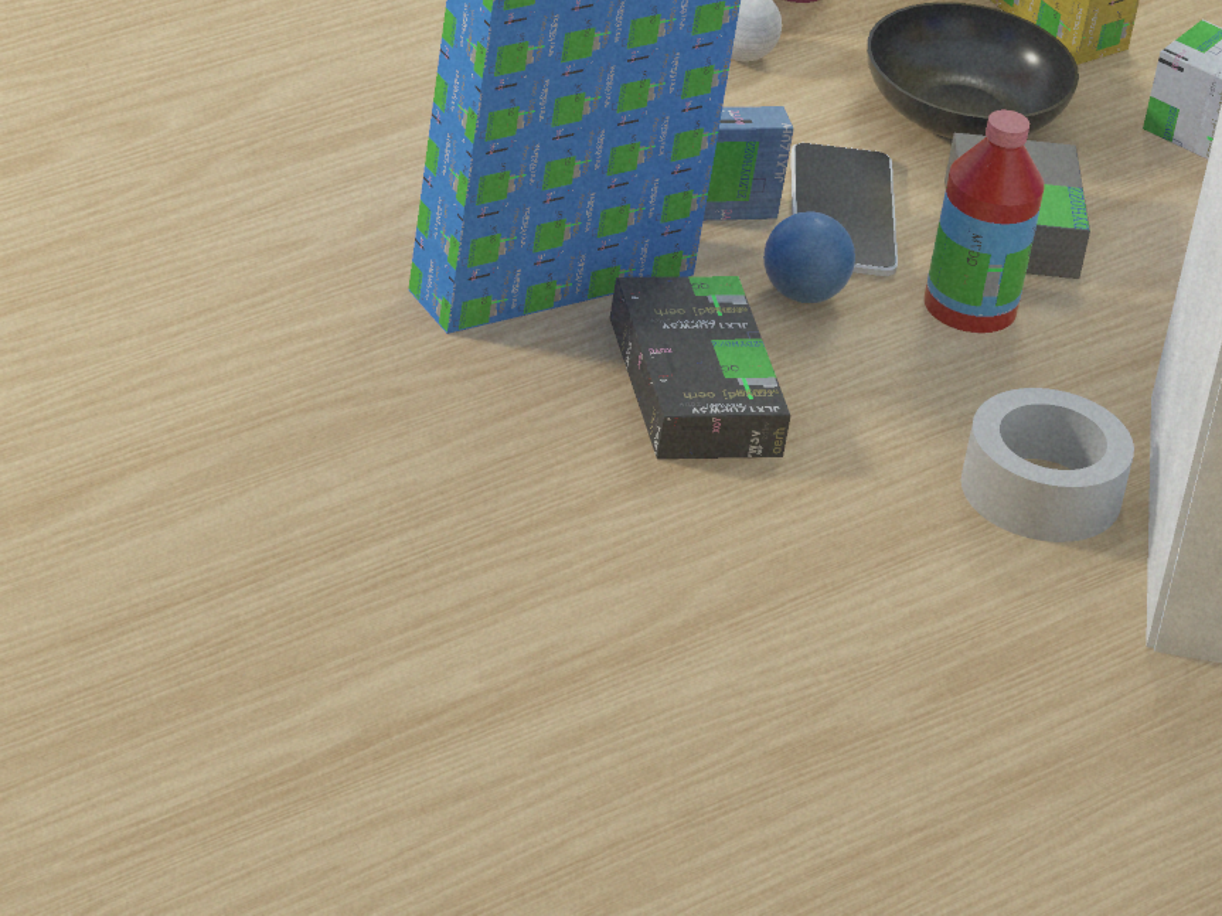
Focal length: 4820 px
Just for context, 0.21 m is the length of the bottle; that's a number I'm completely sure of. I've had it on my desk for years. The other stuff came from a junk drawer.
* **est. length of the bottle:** 0.21 m
